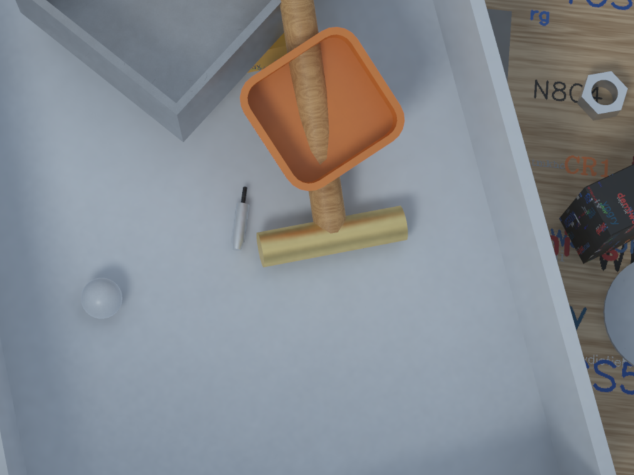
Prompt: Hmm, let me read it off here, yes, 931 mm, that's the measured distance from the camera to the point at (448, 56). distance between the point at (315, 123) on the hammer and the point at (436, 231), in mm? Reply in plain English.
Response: Going straight from the point at (315, 123) on the hammer to the point at (436, 231) covers 99 mm.

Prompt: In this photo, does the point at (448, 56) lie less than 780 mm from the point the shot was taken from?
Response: no

